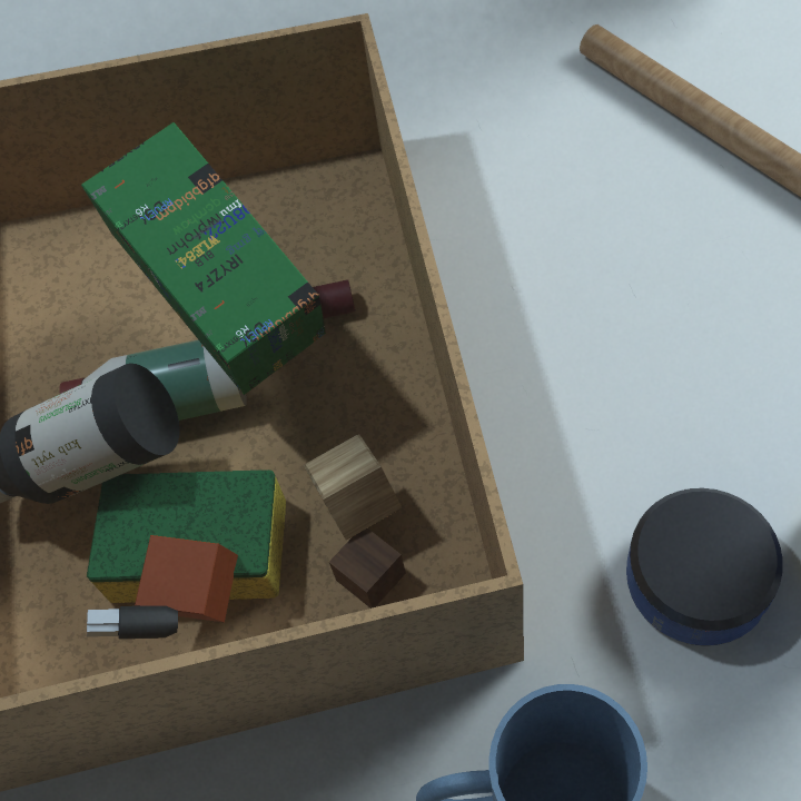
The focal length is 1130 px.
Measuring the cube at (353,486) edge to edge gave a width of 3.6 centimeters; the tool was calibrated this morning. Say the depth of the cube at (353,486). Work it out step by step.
Actual span = 3.6 cm (from the question)
Opposite edges: (325, 502), (382, 469)
Span in pixels = √((382 - 325)² + (502 - 469)²) = 66 px
Depth = focal length × actual span / span in pixels = 1130 × 3.6 / 66 = 61.6 cm
